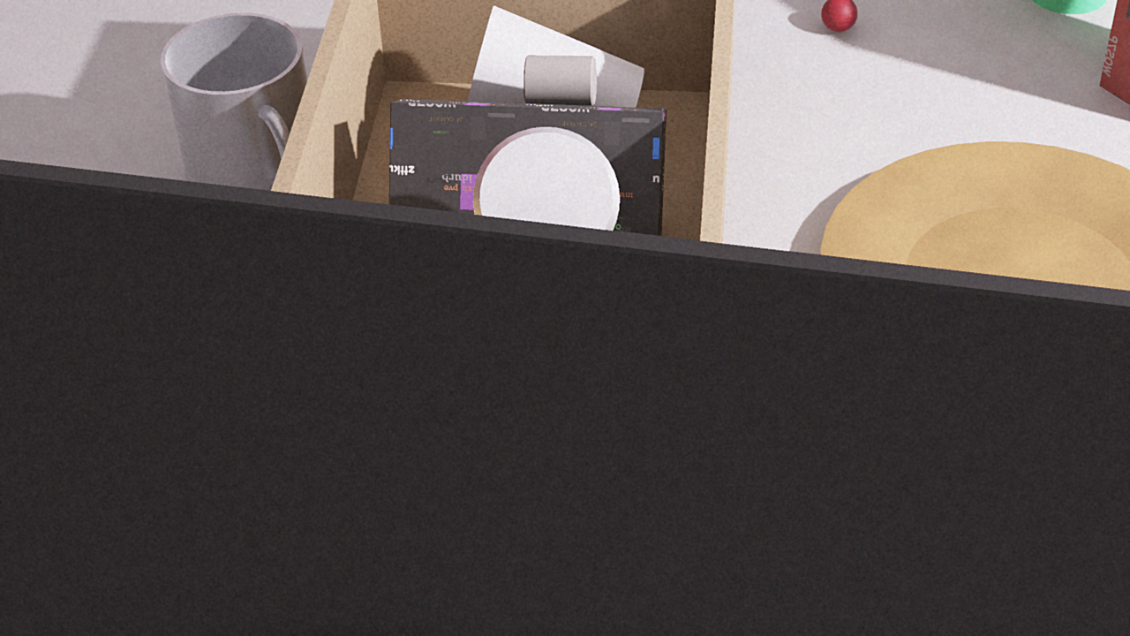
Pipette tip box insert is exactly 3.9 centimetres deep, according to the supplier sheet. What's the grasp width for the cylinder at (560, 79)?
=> 3 centimetres
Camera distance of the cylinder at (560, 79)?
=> 119 centimetres
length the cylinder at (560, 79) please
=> 4.6 centimetres
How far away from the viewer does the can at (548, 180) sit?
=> 109.2 centimetres
